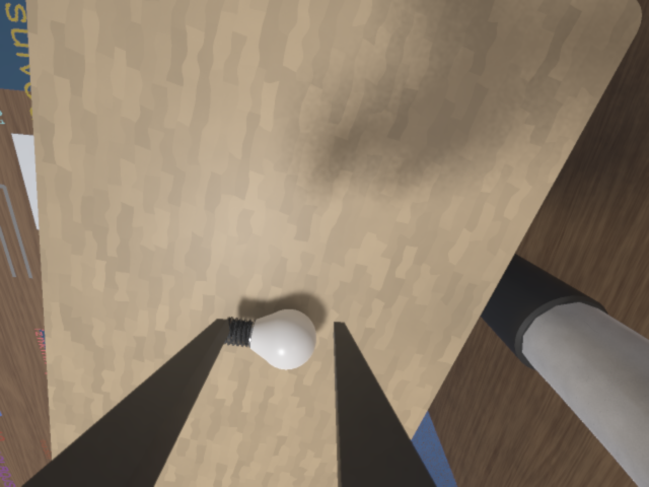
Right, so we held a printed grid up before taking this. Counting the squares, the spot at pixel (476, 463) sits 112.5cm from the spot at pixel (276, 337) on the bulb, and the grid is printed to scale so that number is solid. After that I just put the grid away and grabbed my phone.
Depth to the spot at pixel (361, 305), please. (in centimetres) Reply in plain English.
The spot at pixel (361, 305) is at a depth of 37.7cm.
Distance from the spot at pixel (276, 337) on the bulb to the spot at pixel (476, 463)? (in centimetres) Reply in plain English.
From the spot at pixel (276, 337) on the bulb to the spot at pixel (476, 463) it is 112.5cm.
